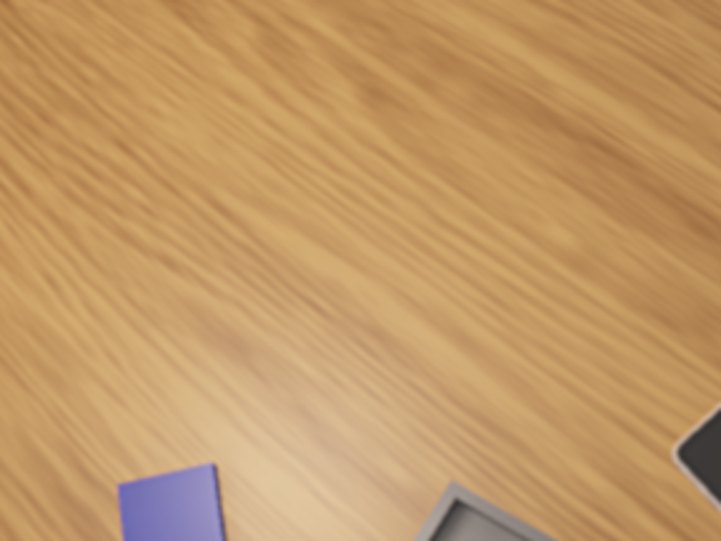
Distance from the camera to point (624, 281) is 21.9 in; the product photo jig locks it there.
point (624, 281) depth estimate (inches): 21.9
